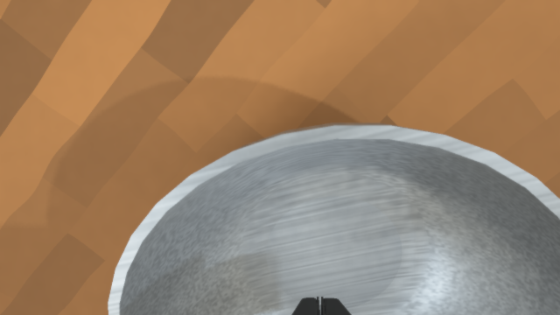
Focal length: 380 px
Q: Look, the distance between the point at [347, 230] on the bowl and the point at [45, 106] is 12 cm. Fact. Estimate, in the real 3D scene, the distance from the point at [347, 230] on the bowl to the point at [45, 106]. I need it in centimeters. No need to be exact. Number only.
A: 12
